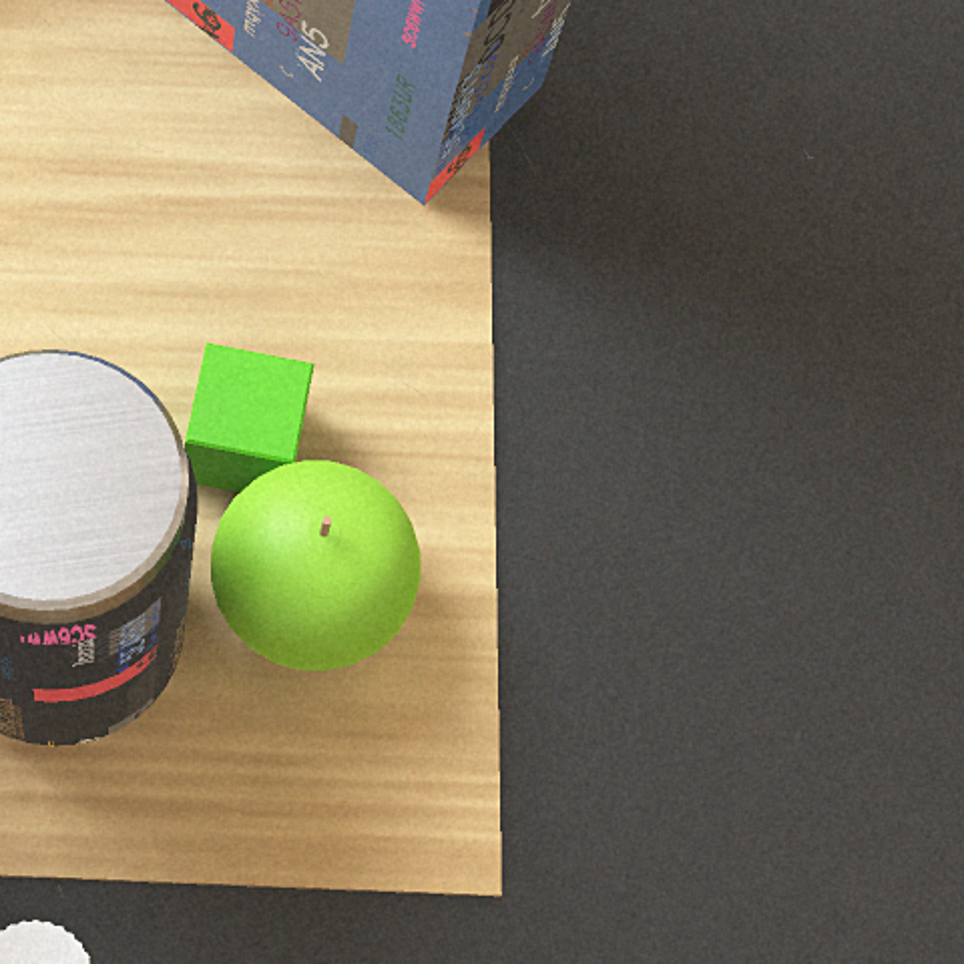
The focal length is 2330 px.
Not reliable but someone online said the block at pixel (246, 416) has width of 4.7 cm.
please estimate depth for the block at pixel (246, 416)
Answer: about 68 cm
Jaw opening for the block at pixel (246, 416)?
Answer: about 3.2 cm
